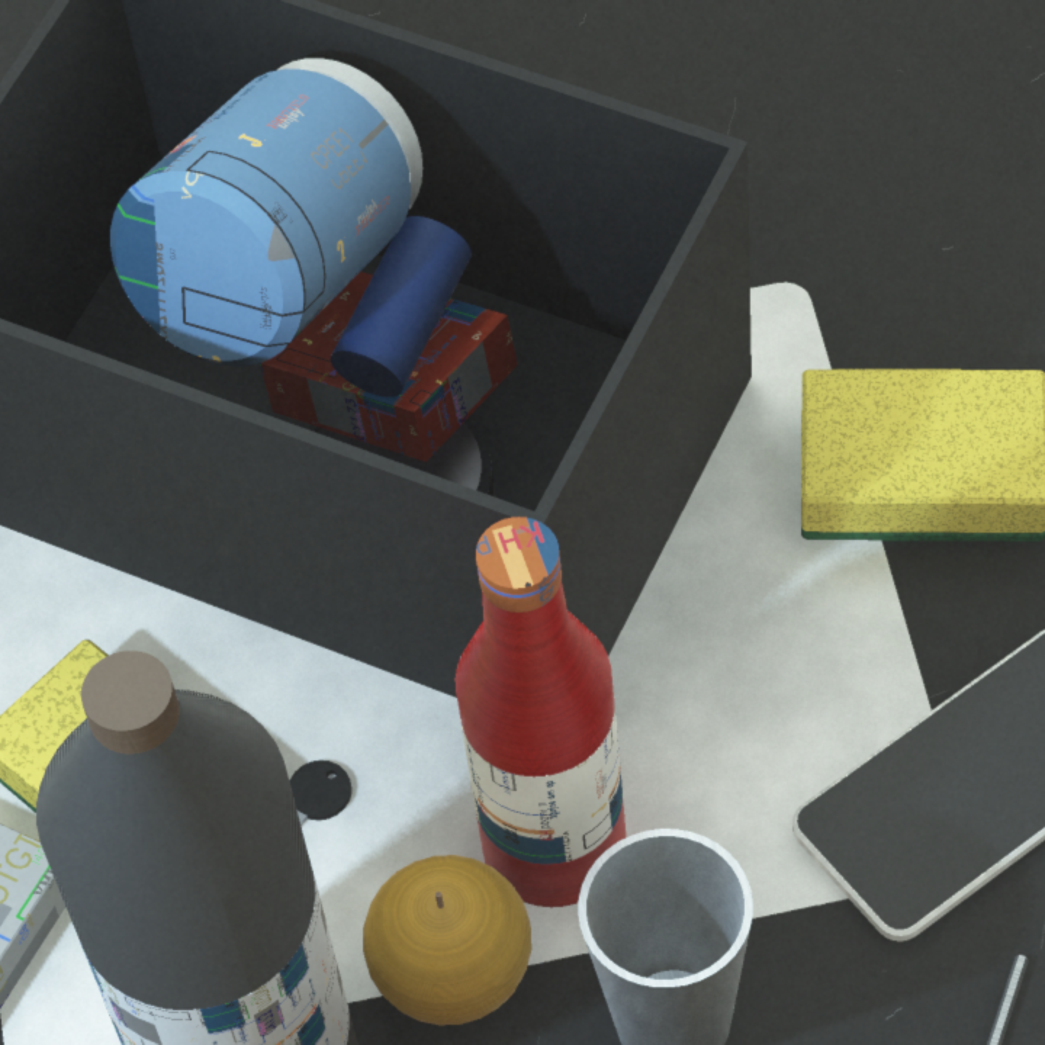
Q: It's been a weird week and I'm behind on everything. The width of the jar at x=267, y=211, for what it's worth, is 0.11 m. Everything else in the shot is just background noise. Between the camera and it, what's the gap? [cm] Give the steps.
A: Actual size ≈ 11.0 cm, as given
Edges: (193, 133), (345, 285)
Size in the image = √((345 − 193)² + (285 − 133)²) = 215 px
Focal length ≈ 3550 px
Distance from the camera = focal length × actual size / size in the image = 3550 × 11.0 / 215 = 181.6 cm
